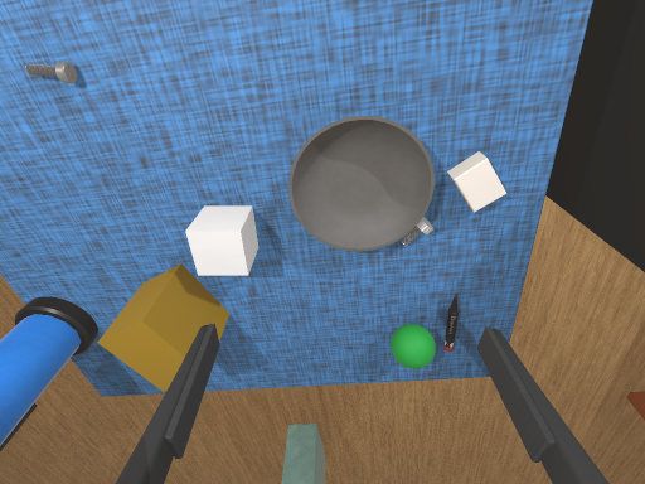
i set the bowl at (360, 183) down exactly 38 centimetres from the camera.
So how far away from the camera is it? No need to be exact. 38 centimetres.
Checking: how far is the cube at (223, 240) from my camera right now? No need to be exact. ~36 centimetres.
